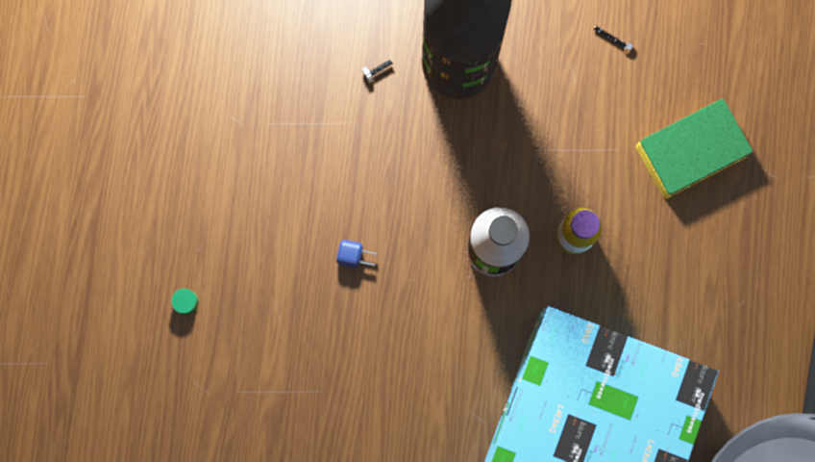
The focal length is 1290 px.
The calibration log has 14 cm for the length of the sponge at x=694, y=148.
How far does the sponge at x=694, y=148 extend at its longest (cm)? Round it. 14 cm
